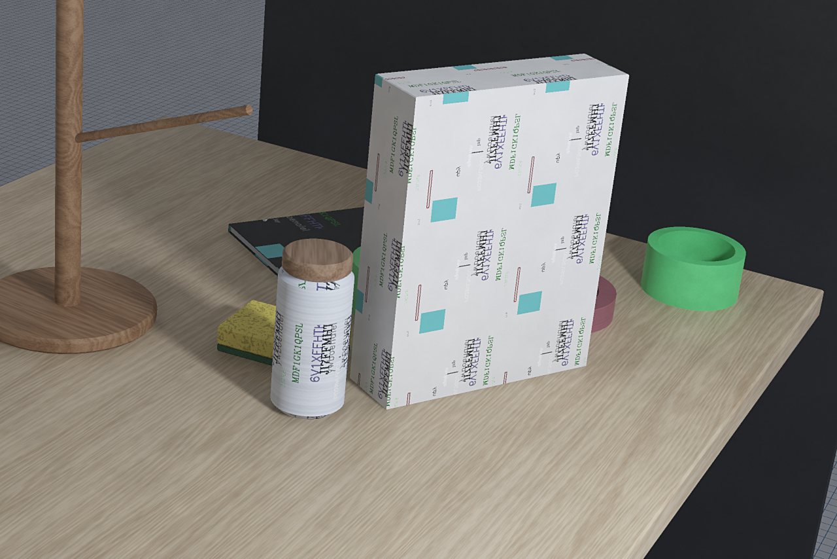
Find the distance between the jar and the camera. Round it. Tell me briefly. The depth of the jar is 1.3 m.
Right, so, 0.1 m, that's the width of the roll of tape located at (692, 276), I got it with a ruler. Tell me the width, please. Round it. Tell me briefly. Width-wise, the roll of tape located at (692, 276) comes in at 0.1 m.
